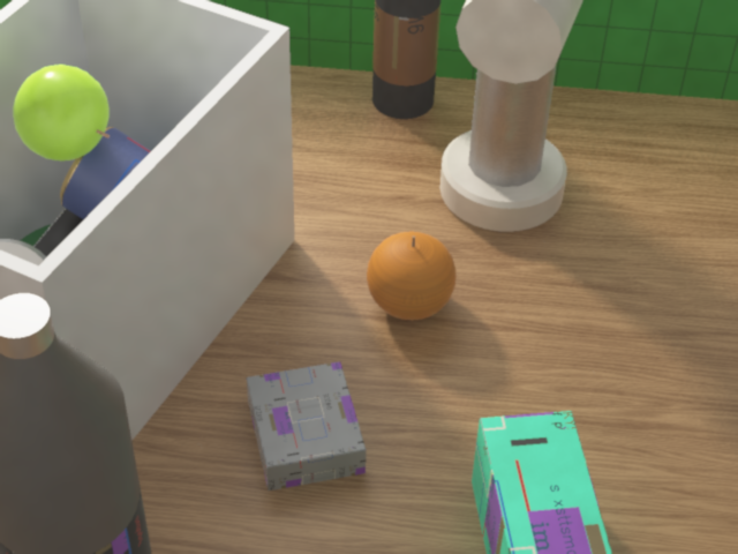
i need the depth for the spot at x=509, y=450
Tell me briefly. Close to 35.7 inches.
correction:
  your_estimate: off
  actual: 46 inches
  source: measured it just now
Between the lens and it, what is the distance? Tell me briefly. From what you told me, 46 inches.
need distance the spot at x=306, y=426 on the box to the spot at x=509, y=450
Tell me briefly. Straight line: 8 inches.
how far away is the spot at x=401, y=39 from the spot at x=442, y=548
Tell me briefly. It comes to 24.6 inches.
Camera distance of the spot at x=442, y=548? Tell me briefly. The camera is 47.7 inches from the spot at x=442, y=548.
